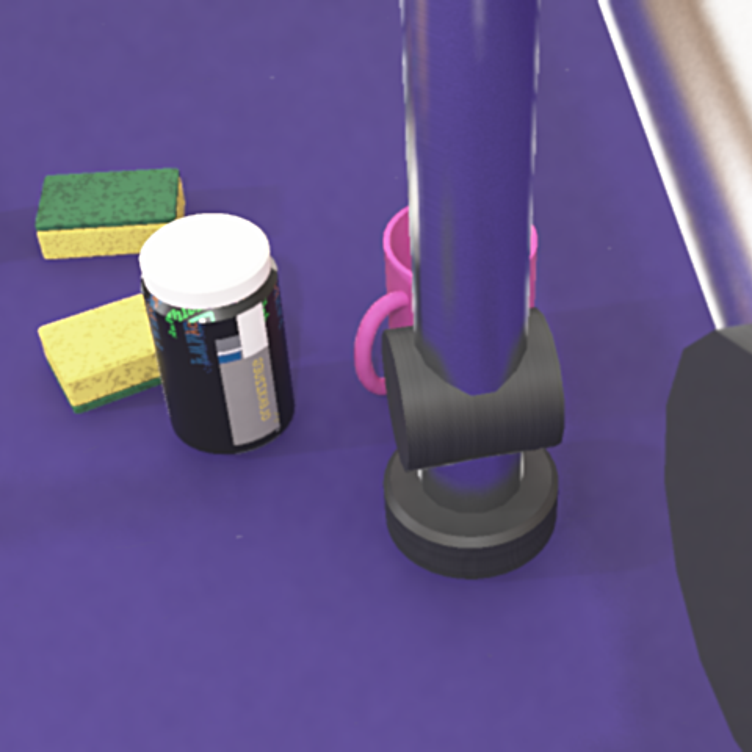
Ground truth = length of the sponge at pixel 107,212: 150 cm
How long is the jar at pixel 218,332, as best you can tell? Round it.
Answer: 14 cm
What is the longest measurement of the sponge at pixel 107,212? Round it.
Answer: It looks closer to 10 cm, so I'd double-check that 150 cm.
